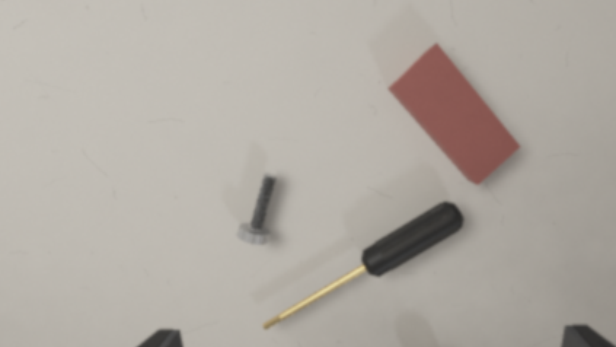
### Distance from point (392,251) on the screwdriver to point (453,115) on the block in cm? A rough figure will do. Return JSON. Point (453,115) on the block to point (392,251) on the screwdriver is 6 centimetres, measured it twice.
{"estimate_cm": 6}

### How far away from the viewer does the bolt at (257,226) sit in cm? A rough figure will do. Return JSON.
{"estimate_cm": 16}

